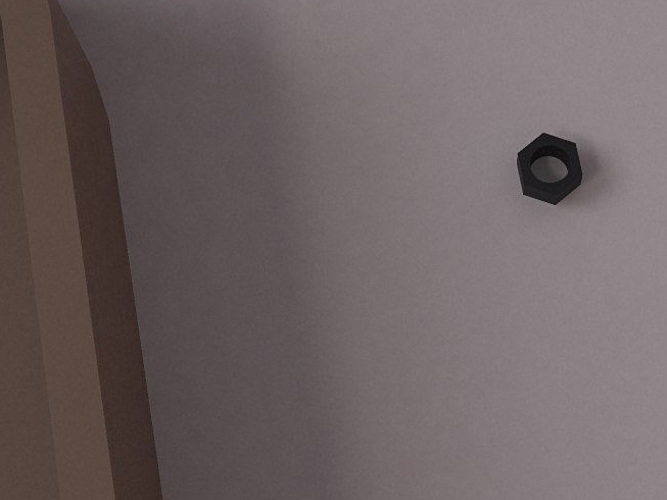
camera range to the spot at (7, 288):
275 millimetres.
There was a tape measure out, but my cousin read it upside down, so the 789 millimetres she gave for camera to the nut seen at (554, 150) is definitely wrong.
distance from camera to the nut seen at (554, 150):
276 millimetres.
